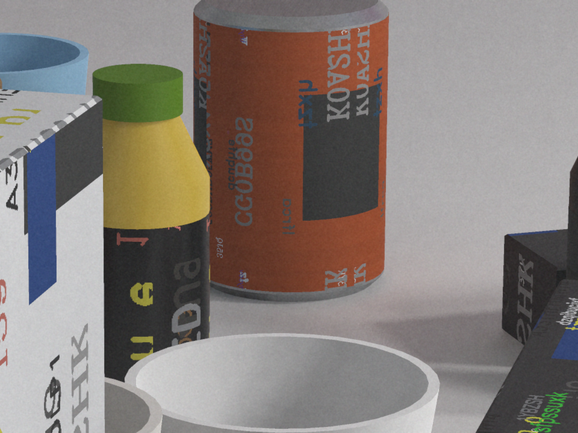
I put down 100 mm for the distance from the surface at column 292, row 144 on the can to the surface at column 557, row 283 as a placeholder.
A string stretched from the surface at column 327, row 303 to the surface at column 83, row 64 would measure 153 mm.
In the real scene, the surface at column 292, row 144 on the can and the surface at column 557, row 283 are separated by 123 mm, point to point.
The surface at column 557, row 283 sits 1122 mm from the camera.
